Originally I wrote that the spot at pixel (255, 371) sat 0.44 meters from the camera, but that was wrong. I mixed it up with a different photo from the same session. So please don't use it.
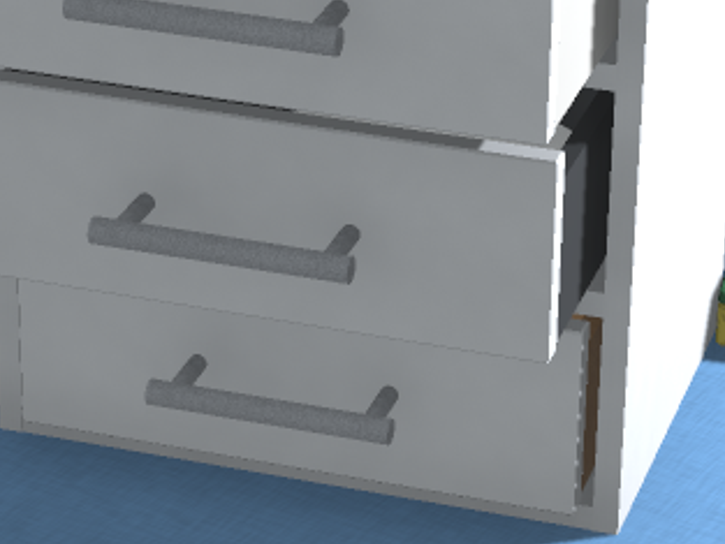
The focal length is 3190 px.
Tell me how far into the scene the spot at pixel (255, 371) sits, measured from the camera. Maybe 1.34 meters.
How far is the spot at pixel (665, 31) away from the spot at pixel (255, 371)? They're about 0.23 meters apart.
